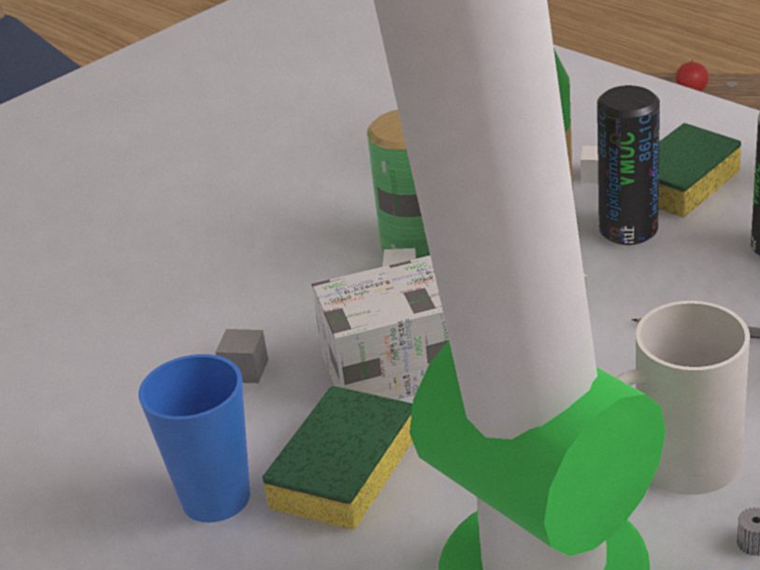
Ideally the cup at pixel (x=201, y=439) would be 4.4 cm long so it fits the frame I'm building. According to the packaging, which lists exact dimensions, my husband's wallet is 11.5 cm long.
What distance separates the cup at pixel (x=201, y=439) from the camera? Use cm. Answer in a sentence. The cup at pixel (x=201, y=439) is at a depth of 94.2 cm.
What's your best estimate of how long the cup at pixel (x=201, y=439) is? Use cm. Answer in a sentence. The overall length of the cup at pixel (x=201, y=439) works out to 11.5 cm.
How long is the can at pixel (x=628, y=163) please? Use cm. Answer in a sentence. The overall length of the can at pixel (x=628, y=163) works out to 13.9 cm.
